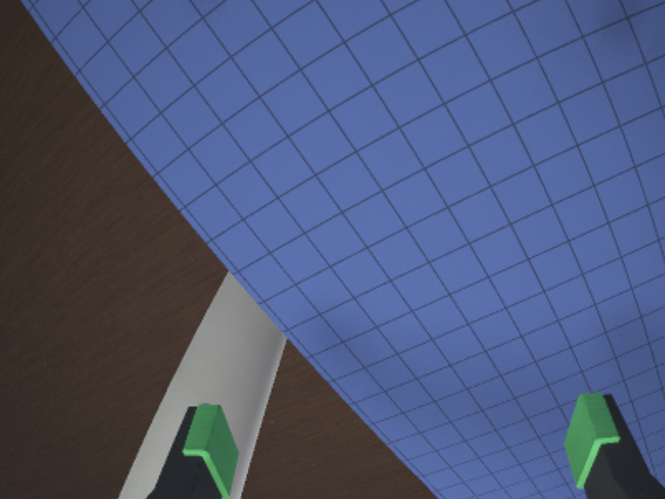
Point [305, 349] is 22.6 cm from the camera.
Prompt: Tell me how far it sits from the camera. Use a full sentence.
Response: In camera coordinates, point [305, 349] has a depth of 22.6 cm.

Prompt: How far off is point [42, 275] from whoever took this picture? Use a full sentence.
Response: Point [42, 275] is at a depth of 137.8 cm.

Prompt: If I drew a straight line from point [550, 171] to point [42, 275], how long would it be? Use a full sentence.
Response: The distance from point [550, 171] to point [42, 275] is 153.1 cm.

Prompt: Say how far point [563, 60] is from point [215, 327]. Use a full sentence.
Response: The 3D distance between point [563, 60] and point [215, 327] comes to 44.5 cm.

